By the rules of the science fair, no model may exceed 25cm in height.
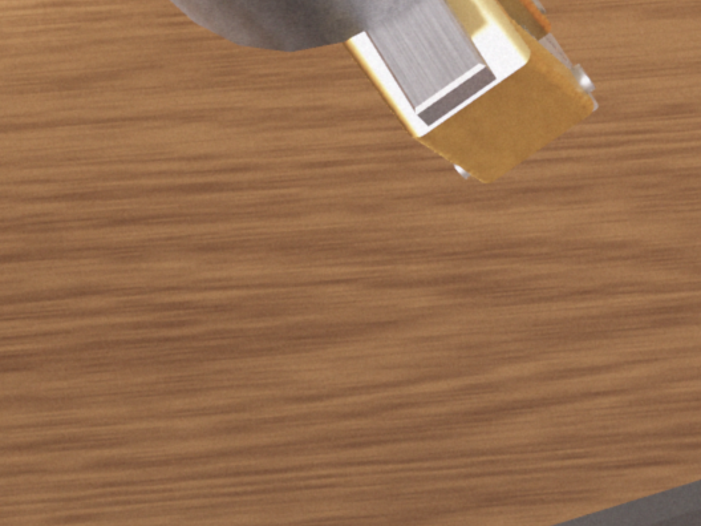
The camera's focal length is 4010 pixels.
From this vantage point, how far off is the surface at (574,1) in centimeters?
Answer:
Depth: 80cm.
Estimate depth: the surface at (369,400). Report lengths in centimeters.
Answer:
Somewhere near 76cm.
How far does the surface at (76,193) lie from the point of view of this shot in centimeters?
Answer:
Close to 77cm.
